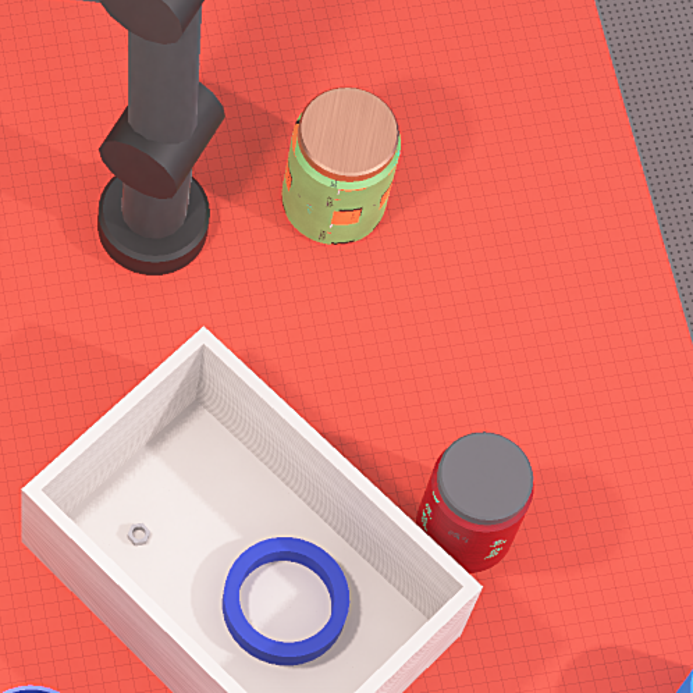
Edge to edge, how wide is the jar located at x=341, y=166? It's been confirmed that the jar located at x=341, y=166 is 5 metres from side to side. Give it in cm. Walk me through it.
5 metres can't be right, so I'll go by the picture.
Depth: about 236.0 cm
Edge pixels: (290, 152), (392, 179)
Size in the image = sqrt((392 - 290)^2 + (179 - 152)^2) = 106 px
Focal length: about 2880 px
True size = depth * size in the image / focal length = 236.0 * 106 / 2880 = 8.7 cm
